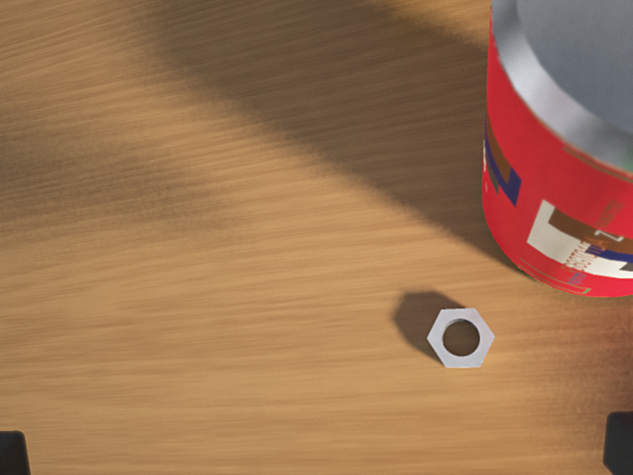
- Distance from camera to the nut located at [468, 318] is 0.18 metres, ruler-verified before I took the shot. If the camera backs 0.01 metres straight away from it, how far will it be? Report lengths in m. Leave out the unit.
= 0.19
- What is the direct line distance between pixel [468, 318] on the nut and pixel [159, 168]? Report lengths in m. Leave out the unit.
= 0.156
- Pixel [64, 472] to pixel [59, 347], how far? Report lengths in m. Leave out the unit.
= 0.053
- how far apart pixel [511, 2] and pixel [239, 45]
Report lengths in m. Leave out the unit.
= 0.181
